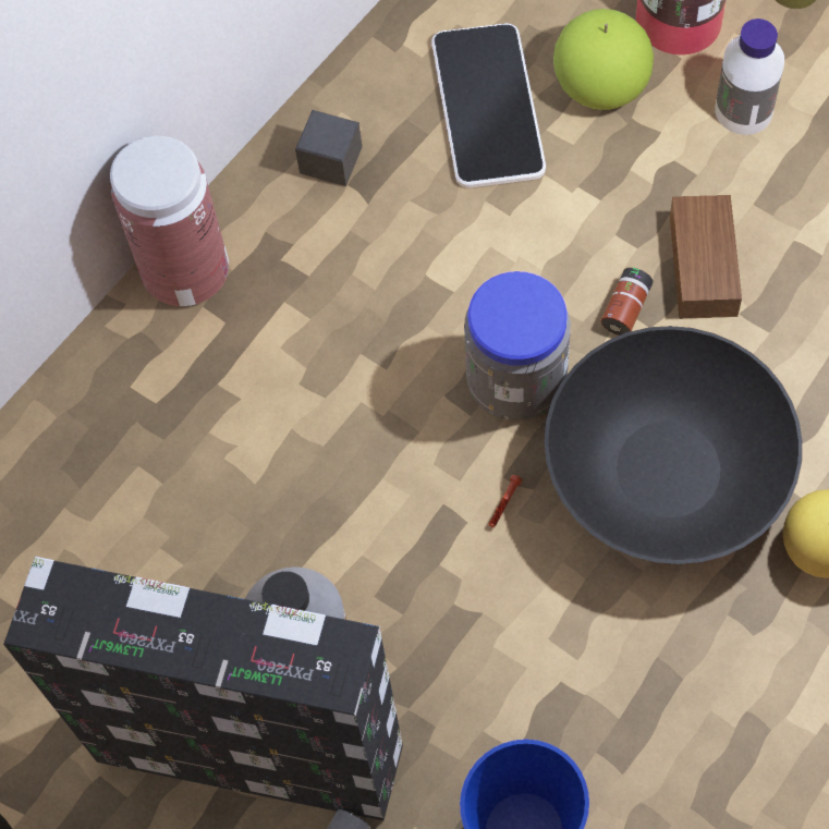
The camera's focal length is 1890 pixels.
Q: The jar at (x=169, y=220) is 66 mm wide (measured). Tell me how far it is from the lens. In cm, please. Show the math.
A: Actual size = 6.6 cm (as stated)
Endpoints: (127, 235), (212, 206)
Apparent size = √((212 - 127)² + (235 - 206)²) = 90 px
Distance = focal length × actual size / apparent size = 1890 × 6.6 / 90 = 138.6 cm
